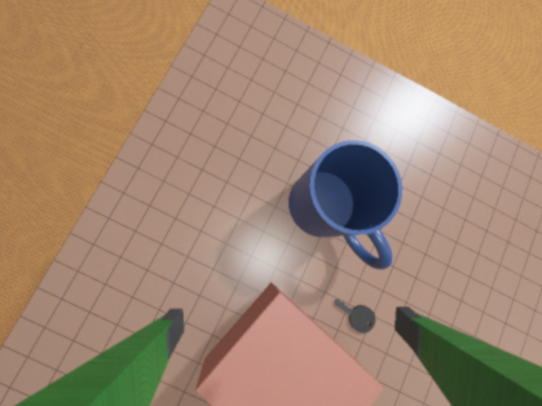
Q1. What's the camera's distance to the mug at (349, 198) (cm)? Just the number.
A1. 25.9

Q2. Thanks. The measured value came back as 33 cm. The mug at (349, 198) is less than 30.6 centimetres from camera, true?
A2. no

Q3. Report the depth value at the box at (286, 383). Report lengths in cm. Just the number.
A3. 22.6

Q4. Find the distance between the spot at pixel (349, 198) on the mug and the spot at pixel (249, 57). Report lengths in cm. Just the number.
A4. 22.9

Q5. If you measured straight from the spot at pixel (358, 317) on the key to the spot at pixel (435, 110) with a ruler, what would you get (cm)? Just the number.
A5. 30.4

